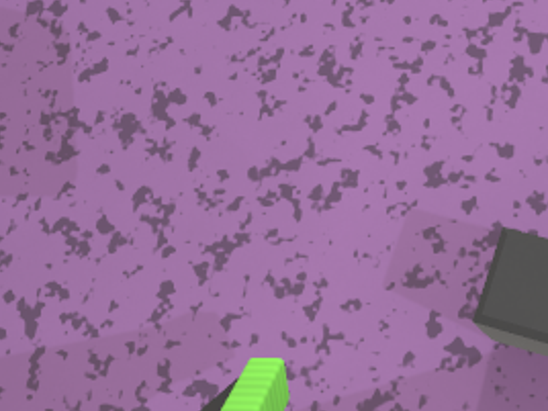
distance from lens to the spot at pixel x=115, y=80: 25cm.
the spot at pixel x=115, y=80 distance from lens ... 25cm
